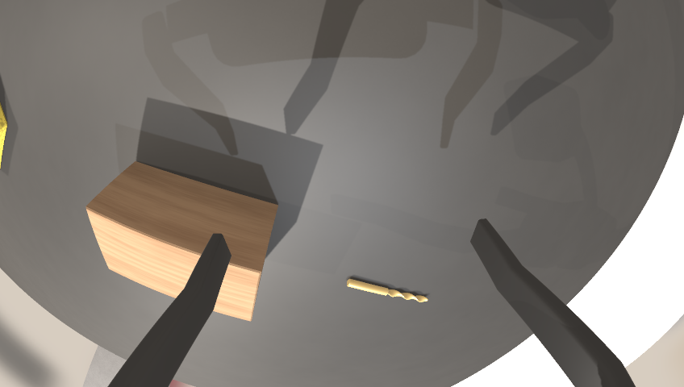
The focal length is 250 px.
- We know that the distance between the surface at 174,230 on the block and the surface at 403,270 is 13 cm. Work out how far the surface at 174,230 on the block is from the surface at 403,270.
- The surface at 174,230 on the block and the surface at 403,270 are 13 cm apart.
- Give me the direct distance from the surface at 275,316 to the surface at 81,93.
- The segment joining the surface at 275,316 and the surface at 81,93 has a length of 20.4 cm.
